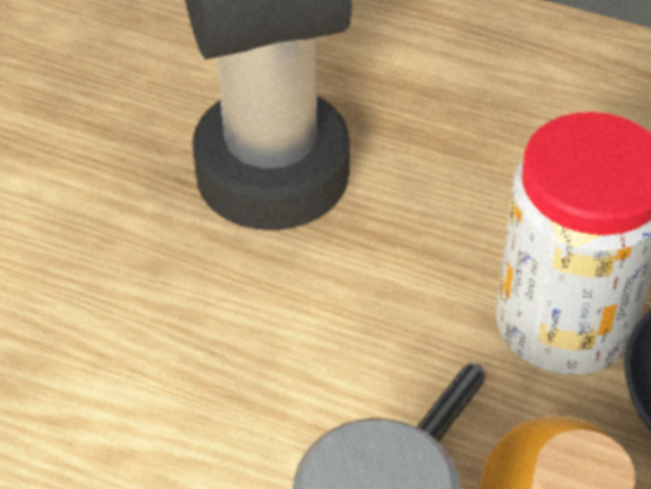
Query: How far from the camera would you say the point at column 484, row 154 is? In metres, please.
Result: 0.827
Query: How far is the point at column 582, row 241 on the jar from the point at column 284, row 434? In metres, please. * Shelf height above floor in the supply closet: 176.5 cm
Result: 0.18
